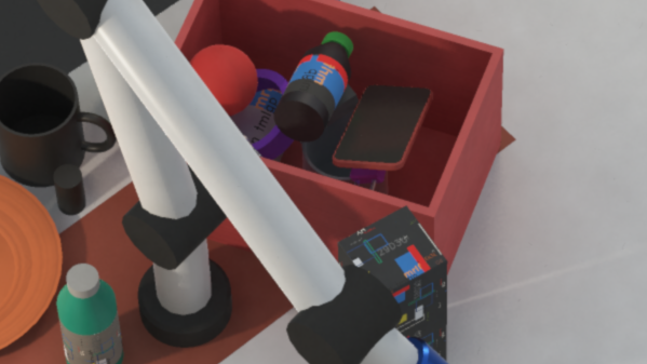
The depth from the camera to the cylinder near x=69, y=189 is 3.58 m.
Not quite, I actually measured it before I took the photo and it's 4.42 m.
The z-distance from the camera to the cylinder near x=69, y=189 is 4.42 m.
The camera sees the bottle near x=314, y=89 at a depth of 4.29 m.
